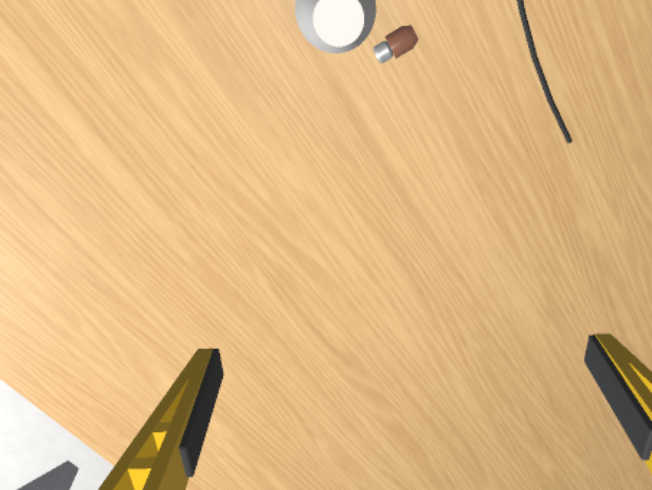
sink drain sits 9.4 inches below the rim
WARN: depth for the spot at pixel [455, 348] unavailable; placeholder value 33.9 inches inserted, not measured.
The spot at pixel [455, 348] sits 26 inches from the camera.
